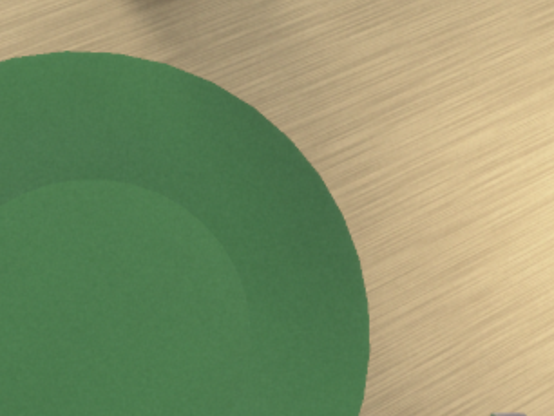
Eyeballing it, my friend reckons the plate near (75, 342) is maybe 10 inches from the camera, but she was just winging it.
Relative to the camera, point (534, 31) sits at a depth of 14.8 inches.
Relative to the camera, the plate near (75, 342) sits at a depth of 12 inches.
